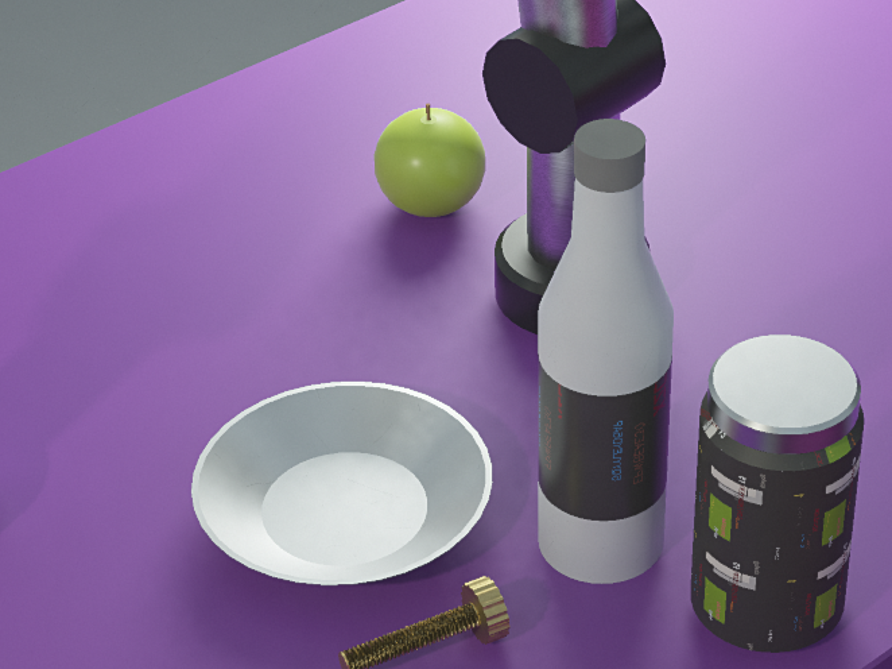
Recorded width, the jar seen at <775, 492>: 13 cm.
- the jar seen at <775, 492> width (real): 13 cm
